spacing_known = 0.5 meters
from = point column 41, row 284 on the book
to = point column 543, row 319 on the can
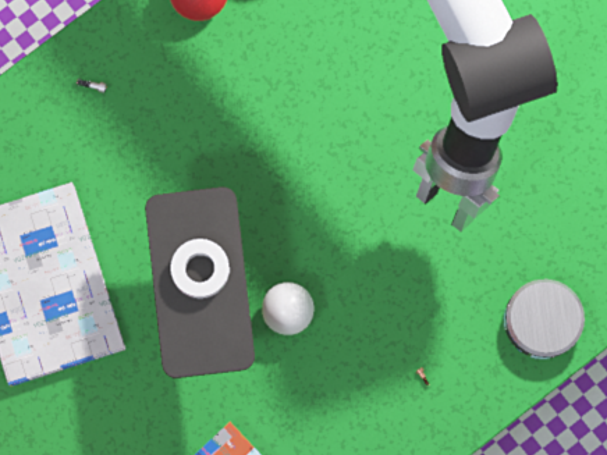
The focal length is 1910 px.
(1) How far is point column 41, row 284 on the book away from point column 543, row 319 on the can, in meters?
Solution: It's 0.5 meters.
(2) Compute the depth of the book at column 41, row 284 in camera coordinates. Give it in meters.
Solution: It's 1.9 meters away.
